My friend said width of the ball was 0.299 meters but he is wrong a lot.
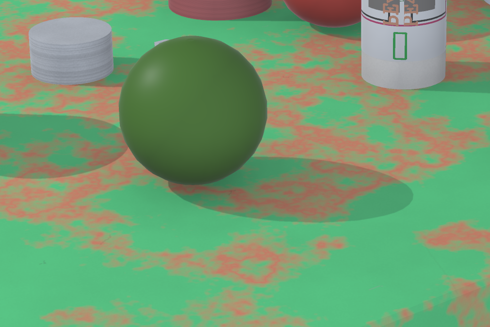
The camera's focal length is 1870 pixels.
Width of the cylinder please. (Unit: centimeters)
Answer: 4.3
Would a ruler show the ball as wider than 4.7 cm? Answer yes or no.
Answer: Yes.
